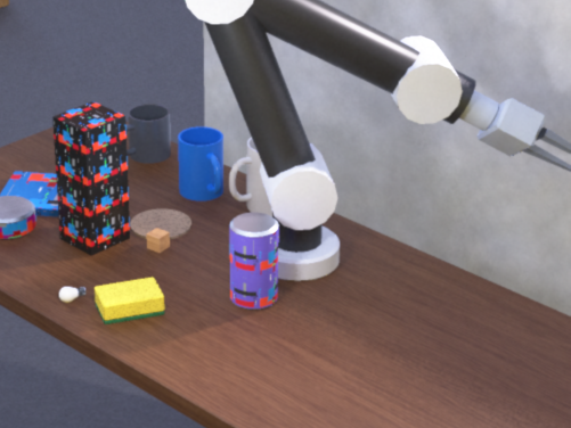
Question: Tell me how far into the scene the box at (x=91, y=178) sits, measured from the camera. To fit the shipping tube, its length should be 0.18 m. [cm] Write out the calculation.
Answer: True size ≈ 21.9 cm
Endpoints: (88, 104), (97, 253)
Size in the image = √((97 - 88)² + (253 - 104)²) = 149 px
Focal length ≈ 1560 px
Depth = focal length × true size / size in the image = 1560 × 21.9 / 149 = 229.3 cm
